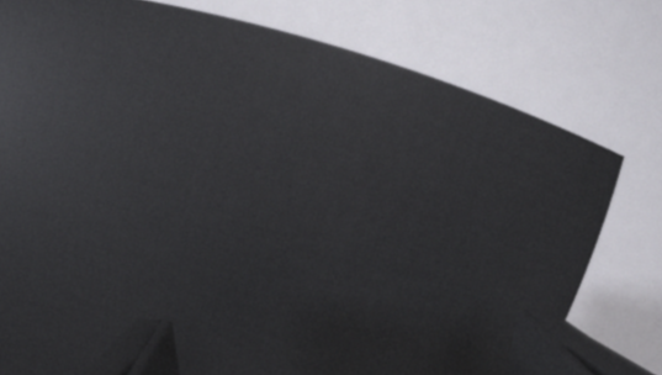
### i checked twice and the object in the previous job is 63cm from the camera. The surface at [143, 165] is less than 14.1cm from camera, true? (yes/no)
yes

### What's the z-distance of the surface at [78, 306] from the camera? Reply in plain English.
Measured from the camera, the surface at [78, 306] is 11.5cm away.

